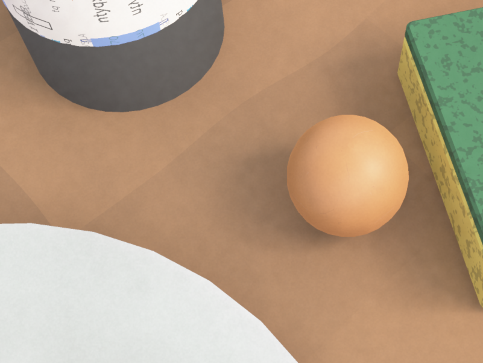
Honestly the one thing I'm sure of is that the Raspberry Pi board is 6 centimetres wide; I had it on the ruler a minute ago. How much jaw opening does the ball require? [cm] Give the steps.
Depth ≈ 25.0 cm
Opposite edges: (287, 175), (408, 175)
Span in pixels = 408 - 287 = 121 px
Focal length ≈ 790 px
Real span = depth × span in pixels / focal length = 25.0 × 121 / 790 = 3.8 cm
